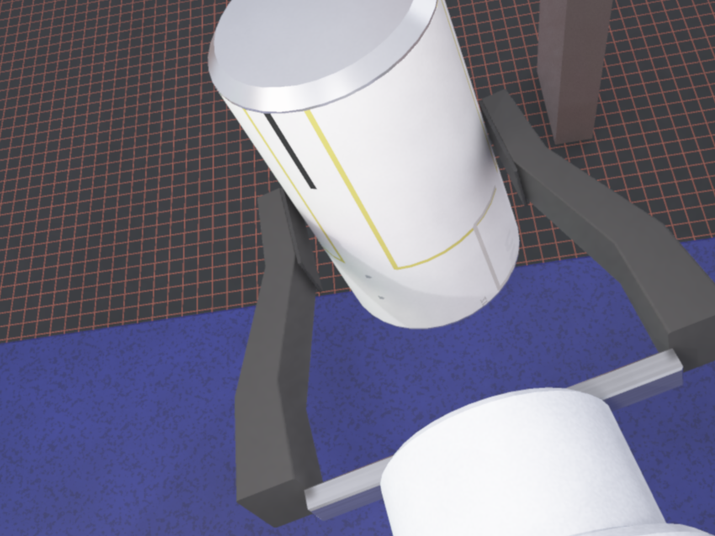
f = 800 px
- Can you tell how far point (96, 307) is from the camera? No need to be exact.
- About 148cm from the camera.
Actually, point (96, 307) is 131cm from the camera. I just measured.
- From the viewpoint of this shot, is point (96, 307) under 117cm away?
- No
